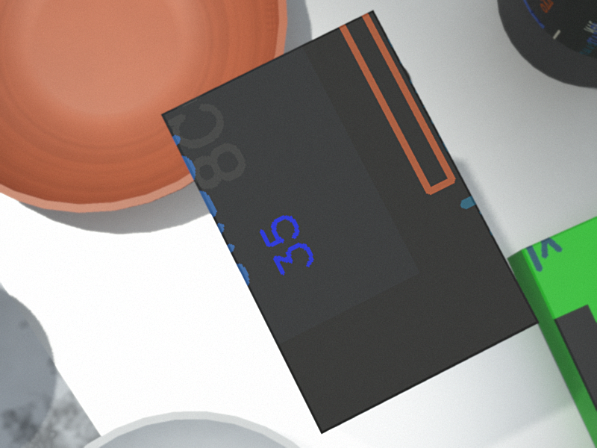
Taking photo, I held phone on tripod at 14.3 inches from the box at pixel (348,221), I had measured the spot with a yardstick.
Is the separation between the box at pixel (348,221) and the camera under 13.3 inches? Nope.
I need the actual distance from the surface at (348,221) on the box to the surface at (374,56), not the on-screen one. About 2 inches.
